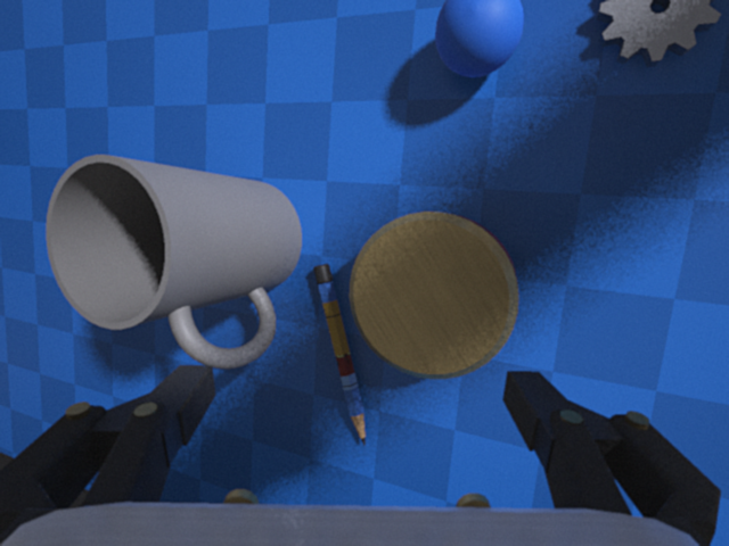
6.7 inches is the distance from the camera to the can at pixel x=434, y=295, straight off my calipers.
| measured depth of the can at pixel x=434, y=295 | 6.7 inches. |
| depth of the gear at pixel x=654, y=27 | 6 inches. |
